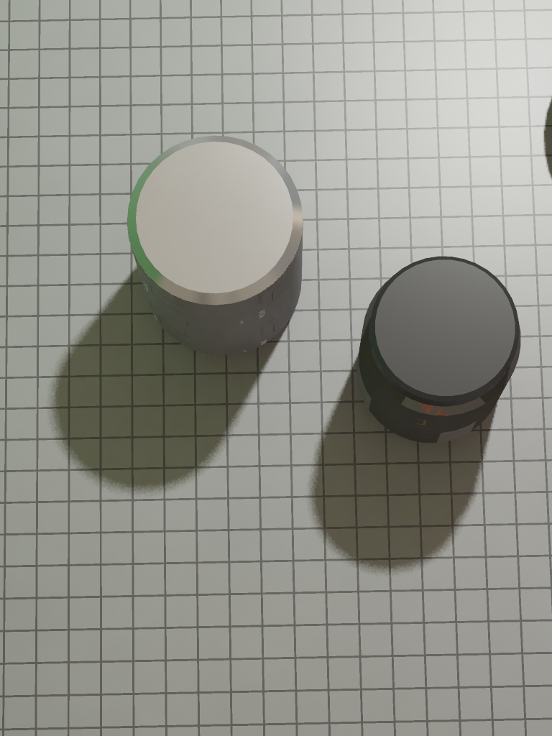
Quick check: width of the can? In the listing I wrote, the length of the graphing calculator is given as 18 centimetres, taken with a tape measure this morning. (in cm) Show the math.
Depth ≈ 82.7 cm
Edges: (131, 245), (302, 245)
Apparent span = 302 − 131 = 171 px
Focal length ≈ 1970 px
Real span = depth × apparent span ÷ focal length = 82.7 × 171 ÷ 1970 = 7.2 cm
